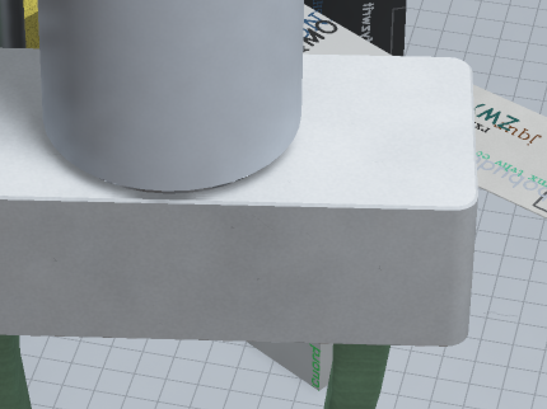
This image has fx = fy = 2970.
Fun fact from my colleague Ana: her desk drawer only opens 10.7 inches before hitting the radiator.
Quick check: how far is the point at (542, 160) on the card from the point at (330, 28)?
6.3 inches.

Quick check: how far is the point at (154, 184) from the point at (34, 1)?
26.4 inches.

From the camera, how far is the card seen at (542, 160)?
48.5 inches.

